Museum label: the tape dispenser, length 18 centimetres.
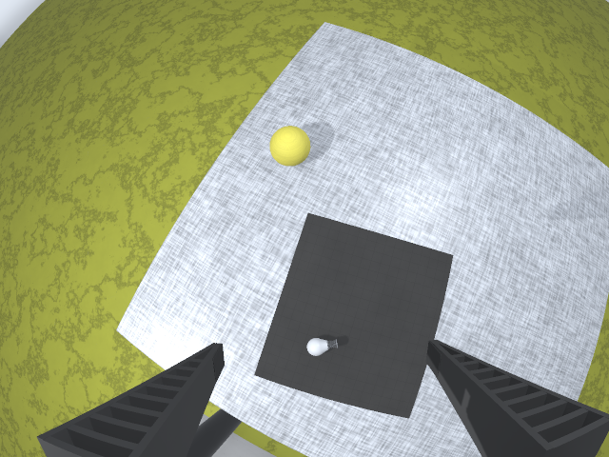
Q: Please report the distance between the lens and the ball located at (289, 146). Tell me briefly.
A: I'd say 47 centimetres.
